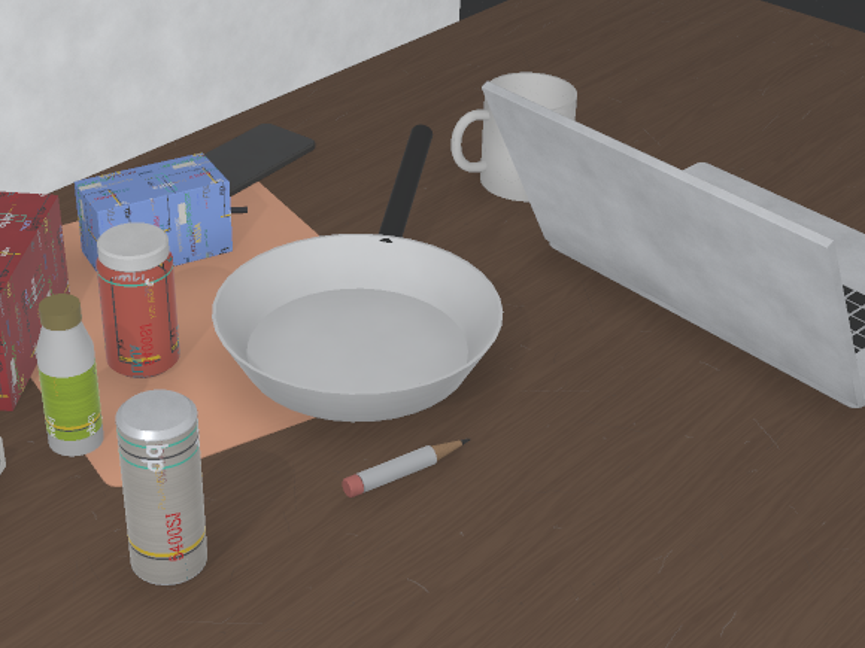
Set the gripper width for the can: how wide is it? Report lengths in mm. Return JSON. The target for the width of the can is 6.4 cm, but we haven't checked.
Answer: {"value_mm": 51}
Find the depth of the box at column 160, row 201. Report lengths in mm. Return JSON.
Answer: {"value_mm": 1337}
